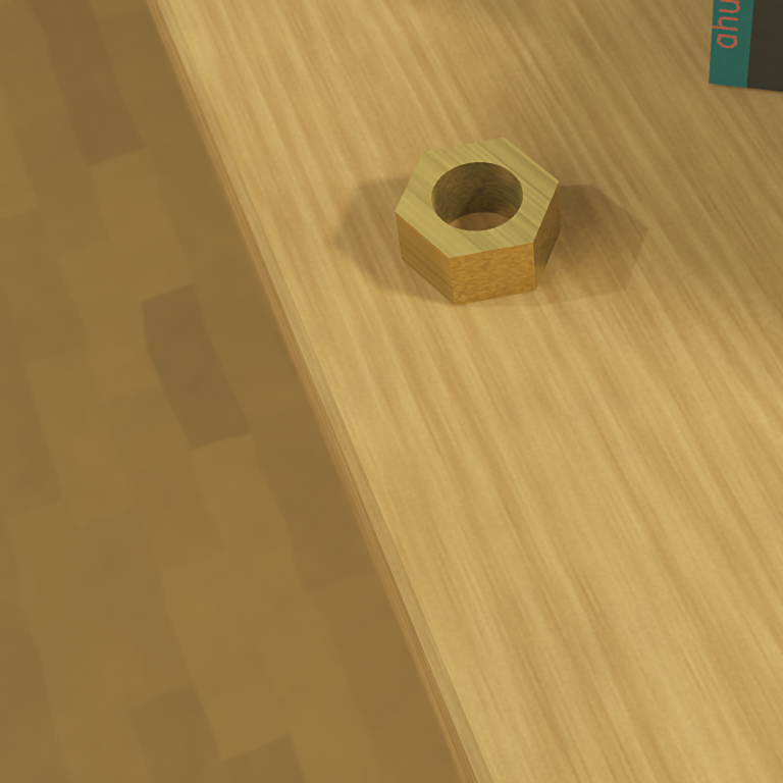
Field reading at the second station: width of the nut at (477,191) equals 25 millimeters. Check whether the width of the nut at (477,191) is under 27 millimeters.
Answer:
Yes.
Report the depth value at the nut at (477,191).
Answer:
289 millimeters.
